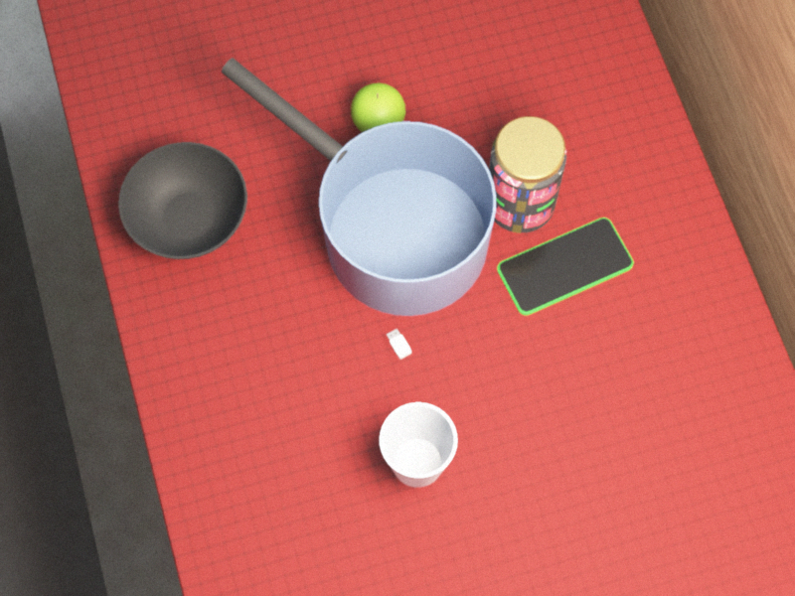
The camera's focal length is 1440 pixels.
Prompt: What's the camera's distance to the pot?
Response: Around 5.7 feet.

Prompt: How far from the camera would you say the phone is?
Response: Around 5.6 feet.

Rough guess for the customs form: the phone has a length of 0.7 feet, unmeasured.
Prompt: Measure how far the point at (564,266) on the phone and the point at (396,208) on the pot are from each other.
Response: Around 0.7 feet.

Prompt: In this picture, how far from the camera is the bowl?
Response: Around 5.7 feet.

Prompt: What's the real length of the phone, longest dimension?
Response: Around 0.5 feet.

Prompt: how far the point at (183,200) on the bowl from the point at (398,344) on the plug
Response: Around 1.1 feet.

